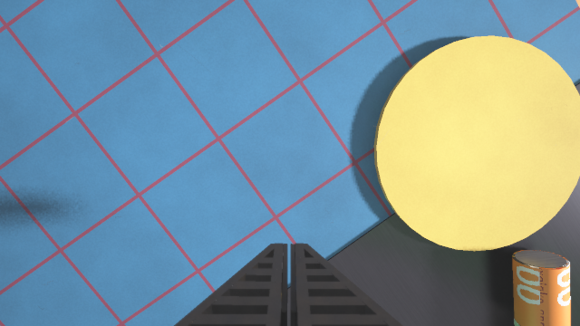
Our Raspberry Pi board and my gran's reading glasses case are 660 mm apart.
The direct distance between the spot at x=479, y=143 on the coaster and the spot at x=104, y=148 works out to 171 mm.
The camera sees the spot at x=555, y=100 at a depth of 148 mm.
